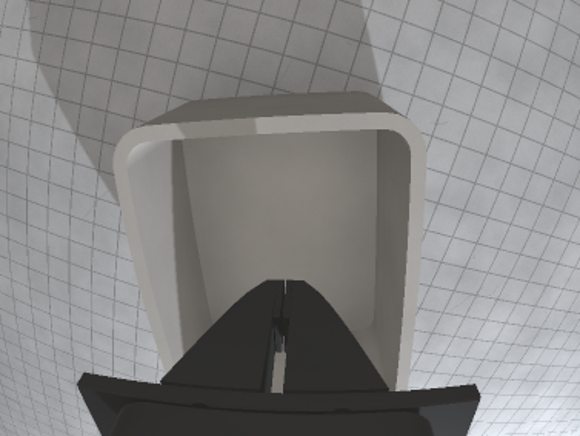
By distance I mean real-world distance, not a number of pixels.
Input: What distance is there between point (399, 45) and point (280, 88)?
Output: Approximately 6.9 cm.
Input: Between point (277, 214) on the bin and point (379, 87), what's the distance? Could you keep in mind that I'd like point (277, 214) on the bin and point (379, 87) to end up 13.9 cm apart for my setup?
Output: Approximately 9.4 cm.
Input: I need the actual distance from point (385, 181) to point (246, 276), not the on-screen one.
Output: Approximately 10.9 cm.
